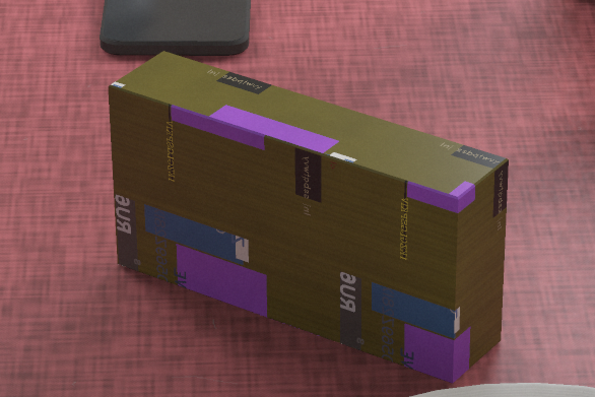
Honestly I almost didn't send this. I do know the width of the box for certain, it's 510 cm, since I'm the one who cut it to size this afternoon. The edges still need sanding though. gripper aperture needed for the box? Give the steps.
510 cm can't be right, so I'll go by the picture.
Depth: about 119.0 cm
Edge pixels: (271, 318), (337, 105)
Apparent span = sqrt((337 - 271)^2 + (318 - 105)^2) = 223 px
Focal length: about 2720 px
Real span = depth * apparent span / focal length = 119.0 * 223 / 2720 = 9.8 cm
